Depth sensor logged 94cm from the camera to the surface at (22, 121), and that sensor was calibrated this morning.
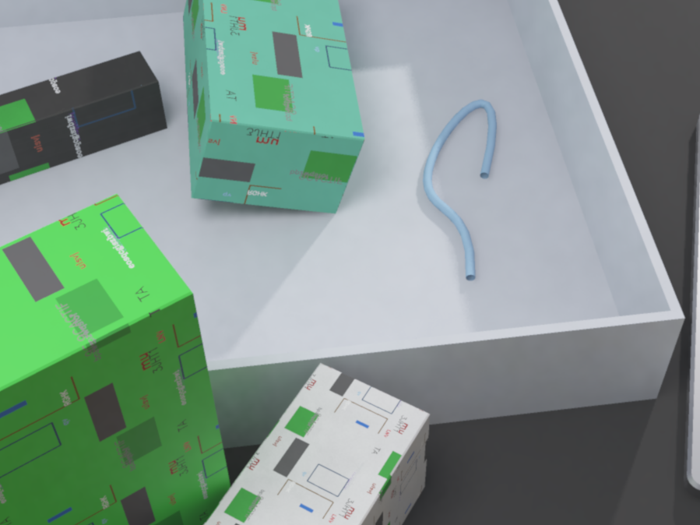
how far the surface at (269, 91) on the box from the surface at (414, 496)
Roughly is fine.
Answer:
34cm.
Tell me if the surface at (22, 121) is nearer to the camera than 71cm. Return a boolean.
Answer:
False
